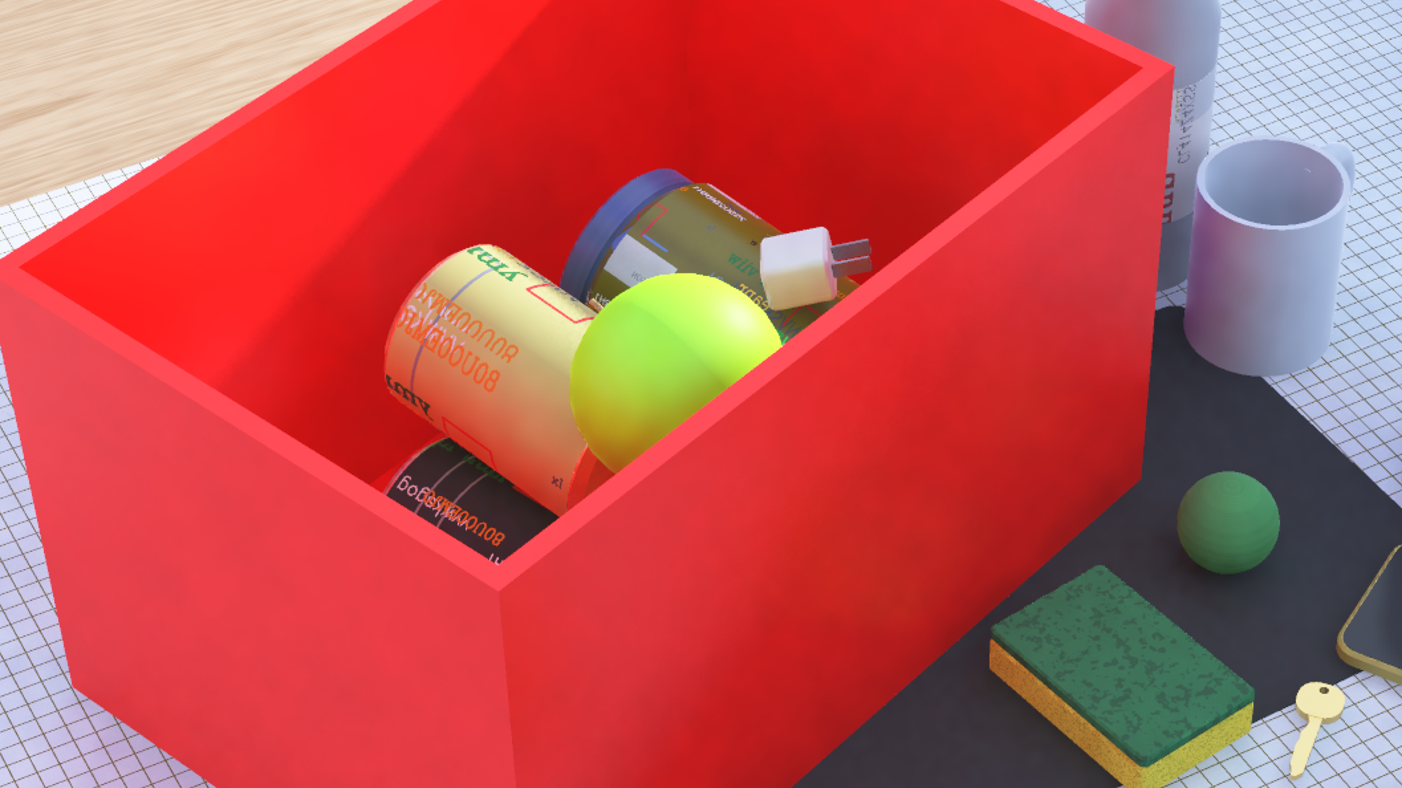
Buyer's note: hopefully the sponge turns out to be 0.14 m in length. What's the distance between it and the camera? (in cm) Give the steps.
Real size ≈ 9.7 cm
Opposite edges: (1034, 602), (1210, 756)
Size in the image = √((1210 − 1034)² + (756 − 602)²) = 234 px
Focal length ≈ 3490 px
Depth = focal length × real size / size in the image = 3490 × 9.7 / 234 = 144.7 cm
